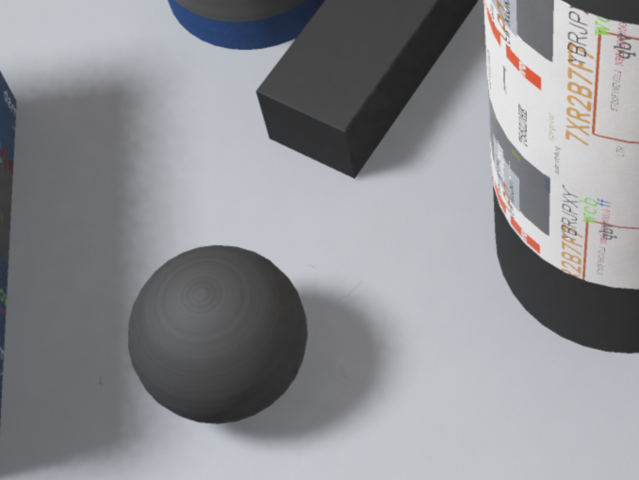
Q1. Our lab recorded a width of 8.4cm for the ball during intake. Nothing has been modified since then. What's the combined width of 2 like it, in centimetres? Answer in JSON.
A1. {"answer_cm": 16.8}

